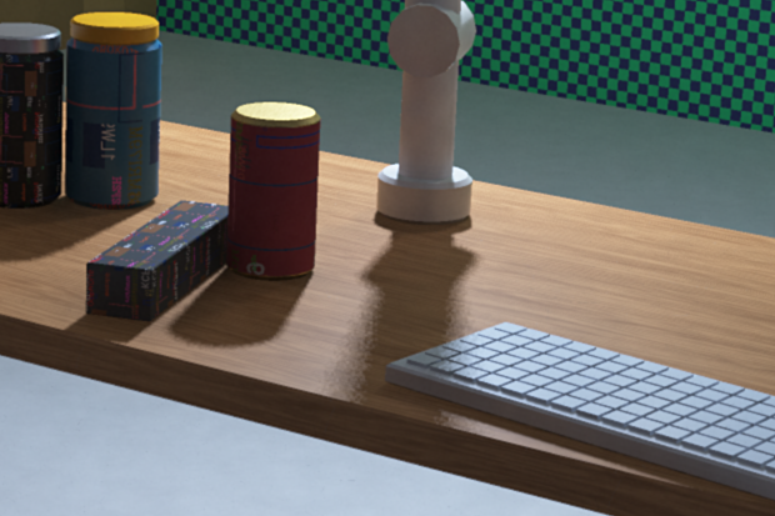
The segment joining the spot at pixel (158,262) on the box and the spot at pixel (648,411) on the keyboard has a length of 0.38 m.
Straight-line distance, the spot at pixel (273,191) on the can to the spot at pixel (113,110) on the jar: 0.23 m.
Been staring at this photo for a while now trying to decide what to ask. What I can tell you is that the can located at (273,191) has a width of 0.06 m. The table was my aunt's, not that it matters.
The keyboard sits 1.33 m from the camera.
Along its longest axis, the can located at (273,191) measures 0.12 m.
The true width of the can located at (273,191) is 0.06 m.
